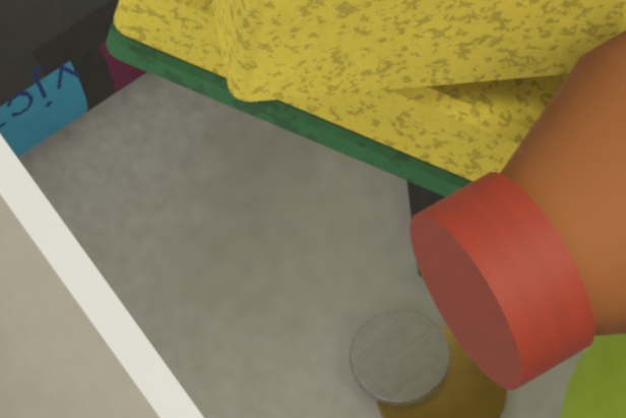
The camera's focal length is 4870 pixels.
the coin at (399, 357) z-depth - 90.6 centimeters
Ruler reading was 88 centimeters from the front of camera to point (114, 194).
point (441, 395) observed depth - 86 centimeters
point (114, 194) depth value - 88 centimeters
